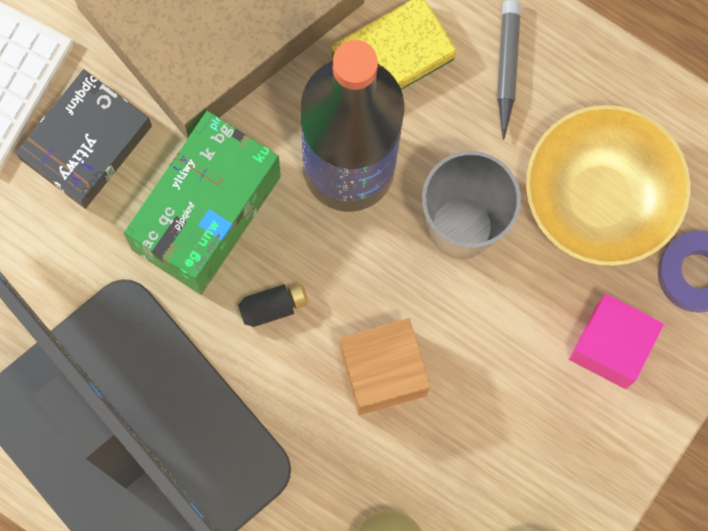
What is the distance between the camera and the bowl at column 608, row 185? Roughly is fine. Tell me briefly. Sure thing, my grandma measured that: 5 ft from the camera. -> 5 ft.
